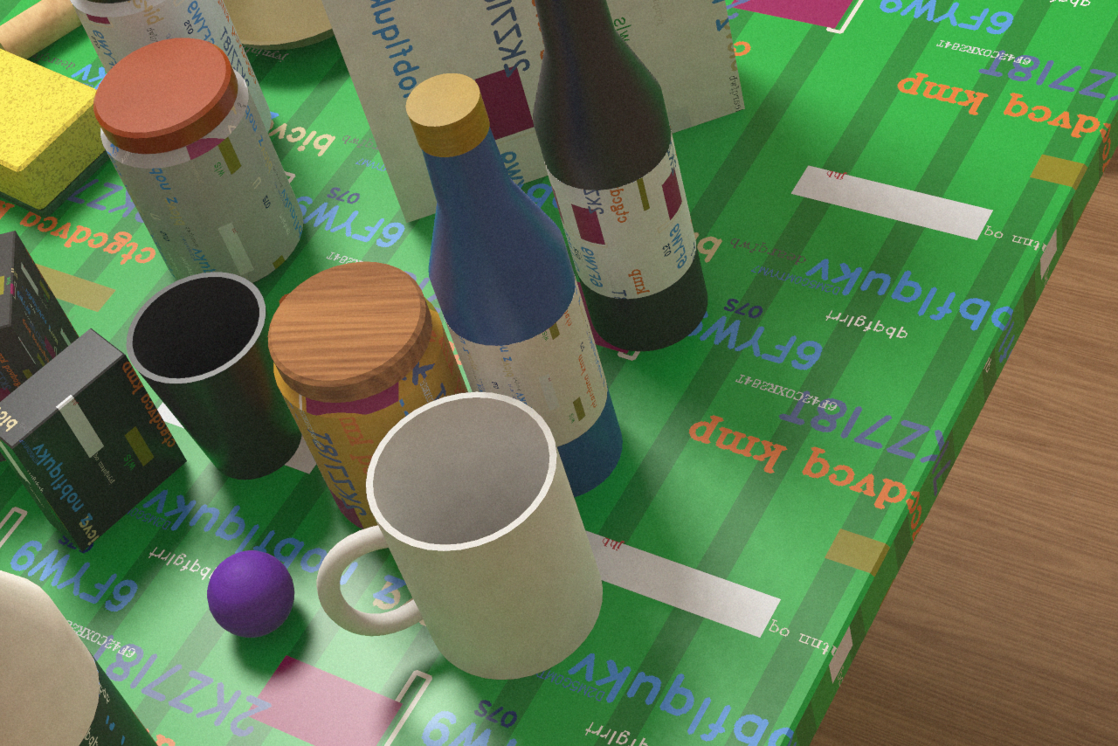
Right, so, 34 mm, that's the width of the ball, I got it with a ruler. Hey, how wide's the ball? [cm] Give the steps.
Actual size = 3.4 cm (given)
No estimate is needed, so the answer is 3.4 cm.
